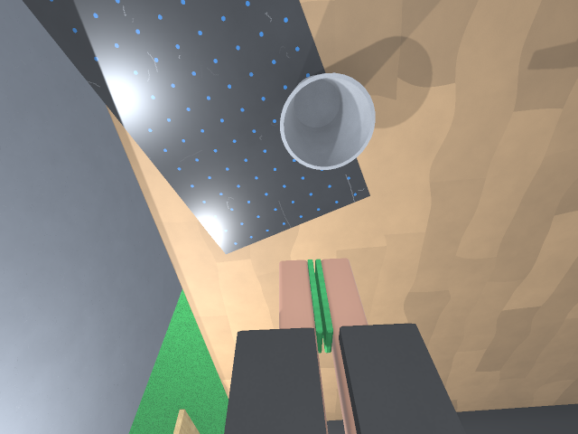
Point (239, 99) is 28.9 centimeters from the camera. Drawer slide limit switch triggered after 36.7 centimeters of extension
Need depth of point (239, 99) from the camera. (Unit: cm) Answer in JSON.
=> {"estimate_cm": 28.9}
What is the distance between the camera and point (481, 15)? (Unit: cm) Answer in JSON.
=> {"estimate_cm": 25.6}
